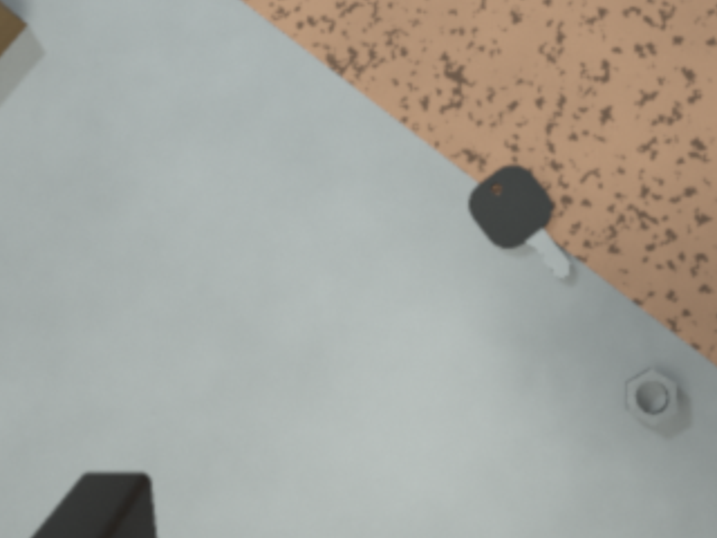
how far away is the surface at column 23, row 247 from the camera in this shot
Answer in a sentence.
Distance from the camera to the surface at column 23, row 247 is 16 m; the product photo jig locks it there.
Roughly 0.346 m. The 16 m figure must have the wrong number or unit.
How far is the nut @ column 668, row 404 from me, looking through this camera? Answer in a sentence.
It's roughly 0.272 m from the lens.
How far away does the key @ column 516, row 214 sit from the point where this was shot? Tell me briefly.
Roughly 0.294 m.
